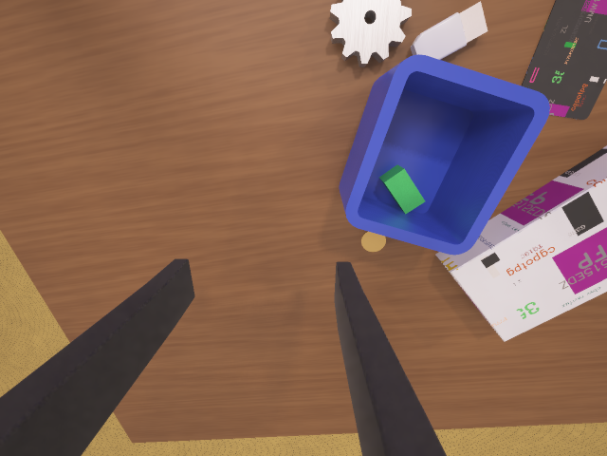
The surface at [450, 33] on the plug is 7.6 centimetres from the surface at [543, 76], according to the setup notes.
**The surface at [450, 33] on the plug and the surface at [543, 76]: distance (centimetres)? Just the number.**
7.6

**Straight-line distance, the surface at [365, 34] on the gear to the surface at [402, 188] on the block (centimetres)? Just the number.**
10.3

